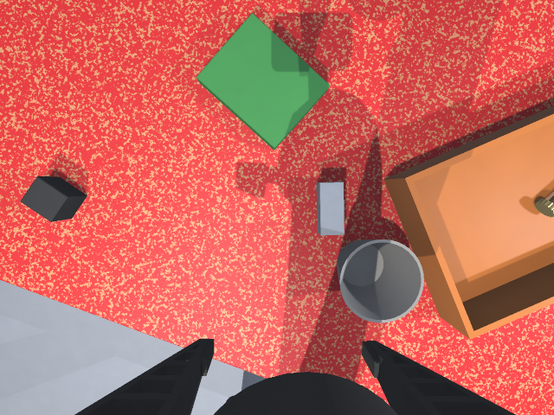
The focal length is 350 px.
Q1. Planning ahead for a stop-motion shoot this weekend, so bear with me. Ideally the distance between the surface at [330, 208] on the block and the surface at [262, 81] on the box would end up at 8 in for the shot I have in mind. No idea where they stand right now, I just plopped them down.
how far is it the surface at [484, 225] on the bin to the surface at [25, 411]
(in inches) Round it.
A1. 66

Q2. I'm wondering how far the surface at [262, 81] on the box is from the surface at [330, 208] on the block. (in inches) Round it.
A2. 6

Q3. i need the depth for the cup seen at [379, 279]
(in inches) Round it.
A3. 17

